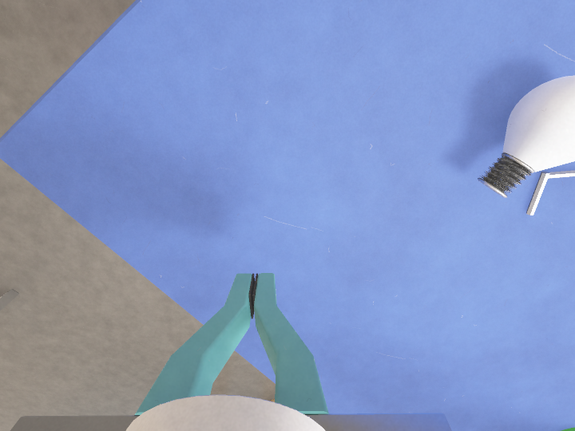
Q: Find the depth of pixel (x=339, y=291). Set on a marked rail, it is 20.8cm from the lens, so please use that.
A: 20.8cm.
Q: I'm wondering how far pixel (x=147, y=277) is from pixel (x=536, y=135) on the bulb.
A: Approx. 23.6cm.
